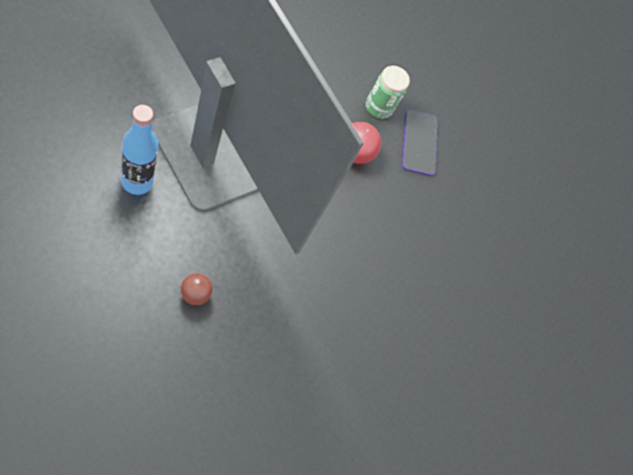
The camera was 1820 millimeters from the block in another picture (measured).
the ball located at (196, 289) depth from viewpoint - 1299 millimeters.
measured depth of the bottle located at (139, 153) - 1277 millimeters.
